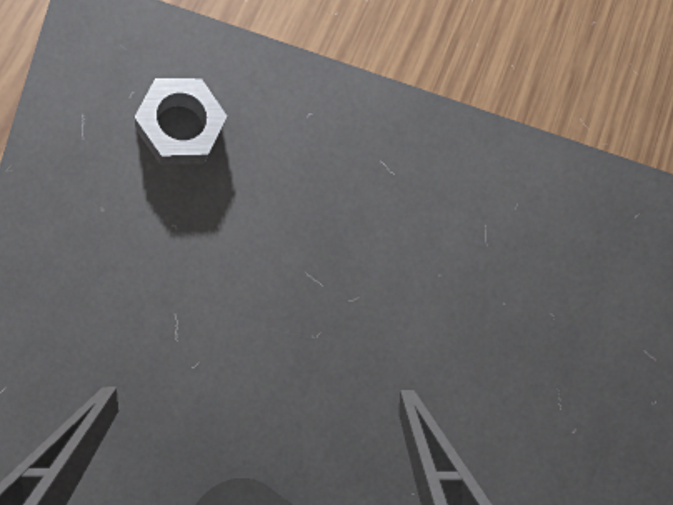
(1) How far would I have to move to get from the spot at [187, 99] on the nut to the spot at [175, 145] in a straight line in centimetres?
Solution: 2.8
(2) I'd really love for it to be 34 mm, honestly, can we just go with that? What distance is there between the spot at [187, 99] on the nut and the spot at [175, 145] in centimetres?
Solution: 2.8
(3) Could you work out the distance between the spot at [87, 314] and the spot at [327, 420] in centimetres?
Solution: 13.5
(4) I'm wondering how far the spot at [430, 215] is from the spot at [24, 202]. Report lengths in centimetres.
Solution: 21.7
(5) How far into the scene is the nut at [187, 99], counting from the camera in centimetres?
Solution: 27.6
